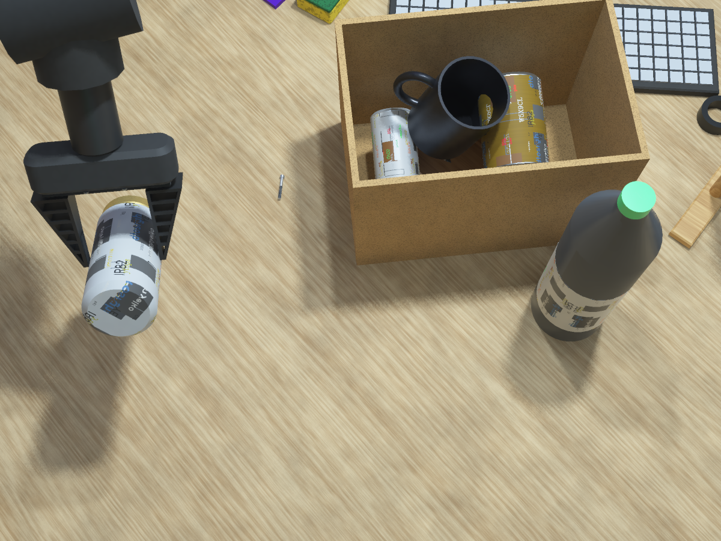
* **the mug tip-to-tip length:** 124 mm.
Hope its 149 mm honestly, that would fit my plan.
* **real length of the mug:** 124 mm.
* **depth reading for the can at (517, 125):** 1009 mm.
